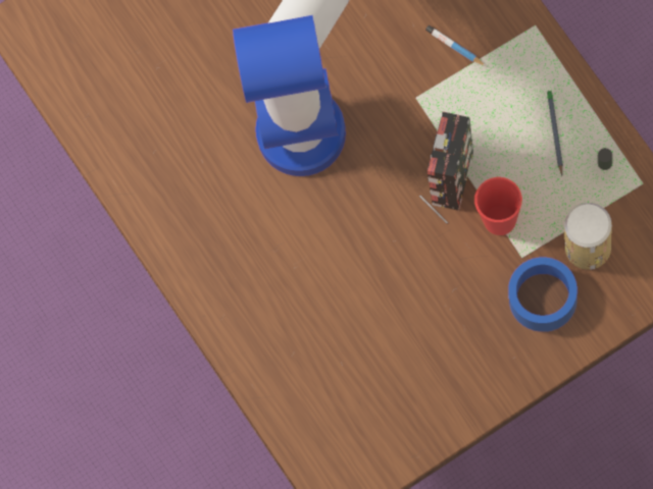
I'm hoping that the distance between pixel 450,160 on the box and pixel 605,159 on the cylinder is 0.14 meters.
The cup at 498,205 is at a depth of 5.28 meters.
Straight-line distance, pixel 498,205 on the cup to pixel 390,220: 0.16 meters.
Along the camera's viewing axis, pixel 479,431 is 5.19 meters out.
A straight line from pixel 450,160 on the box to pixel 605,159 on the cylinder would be 0.26 meters long.
